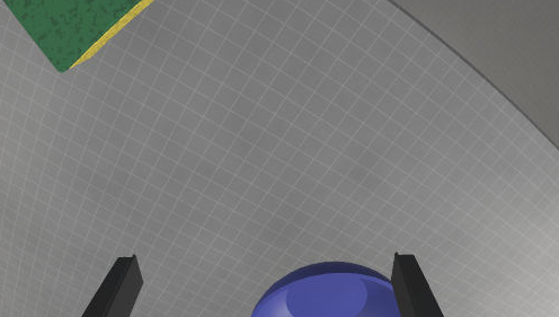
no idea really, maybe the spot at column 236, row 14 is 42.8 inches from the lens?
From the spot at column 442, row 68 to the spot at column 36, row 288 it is 13.4 inches.
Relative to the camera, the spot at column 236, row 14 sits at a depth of 8.2 inches.
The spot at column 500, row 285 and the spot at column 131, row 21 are 12.7 inches apart.
